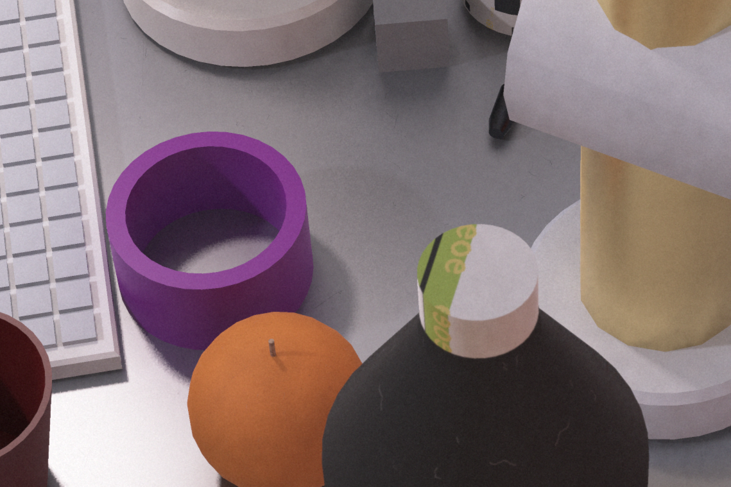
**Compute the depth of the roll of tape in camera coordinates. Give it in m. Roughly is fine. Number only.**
1.4

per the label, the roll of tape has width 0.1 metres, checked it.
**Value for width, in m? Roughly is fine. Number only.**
0.1

